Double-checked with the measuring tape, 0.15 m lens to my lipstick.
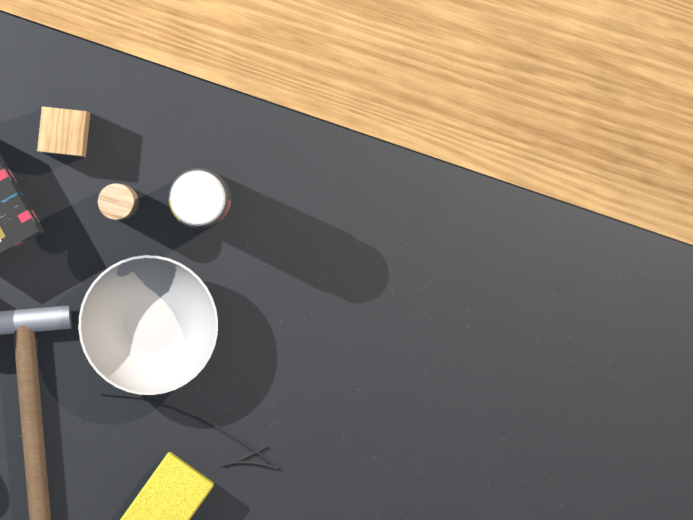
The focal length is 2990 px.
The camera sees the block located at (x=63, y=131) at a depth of 3.41 m.
